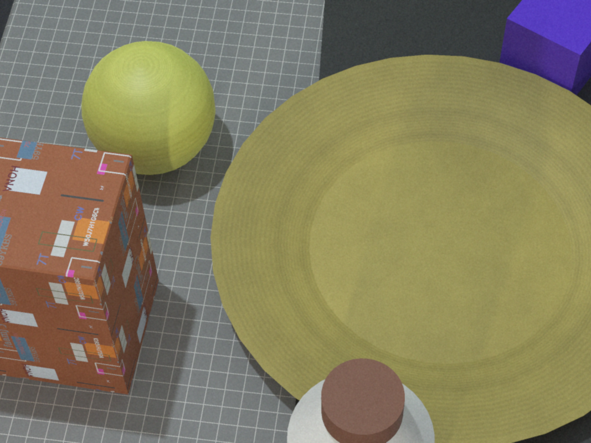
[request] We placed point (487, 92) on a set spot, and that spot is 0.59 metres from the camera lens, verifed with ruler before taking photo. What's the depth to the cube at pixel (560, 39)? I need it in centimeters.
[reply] 57.3 cm.
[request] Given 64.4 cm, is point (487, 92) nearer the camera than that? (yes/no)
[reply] Yes.
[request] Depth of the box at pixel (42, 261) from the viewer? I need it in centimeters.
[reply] 45.3 cm.
